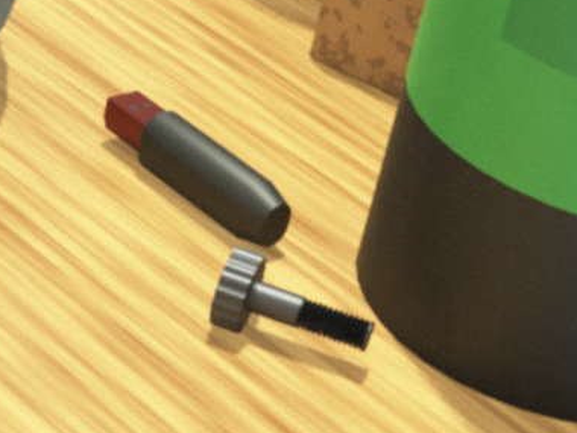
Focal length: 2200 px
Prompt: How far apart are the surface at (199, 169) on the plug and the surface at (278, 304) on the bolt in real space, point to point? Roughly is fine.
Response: It's about 4 centimeters.

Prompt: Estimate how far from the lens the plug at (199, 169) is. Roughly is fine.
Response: Roughly 41 centimeters from the viewpoint.

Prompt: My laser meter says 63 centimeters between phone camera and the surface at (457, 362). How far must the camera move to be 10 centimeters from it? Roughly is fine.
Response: That comes to 53 centimeters.

